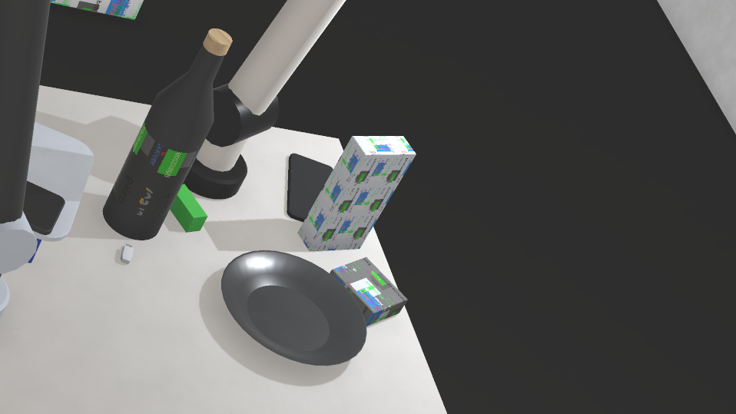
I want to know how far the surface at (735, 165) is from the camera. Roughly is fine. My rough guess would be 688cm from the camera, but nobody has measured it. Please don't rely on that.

505cm

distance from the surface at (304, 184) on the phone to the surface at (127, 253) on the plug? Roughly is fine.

36cm

